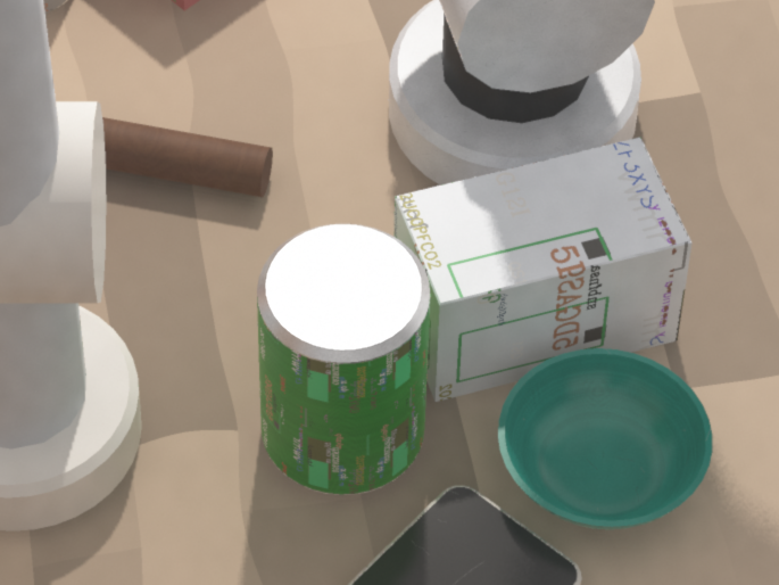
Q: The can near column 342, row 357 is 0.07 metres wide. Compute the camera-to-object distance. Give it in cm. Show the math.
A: Physical size = 7.0 cm, as given
Endpoints: (259, 359), (427, 359)
Size in pixels = 427 - 259 = 168 px
Focal length ≈ 3050 px
Depth = focal length * physical size / size in pixels = 3050 * 7.0 / 168 = 127.1 cm
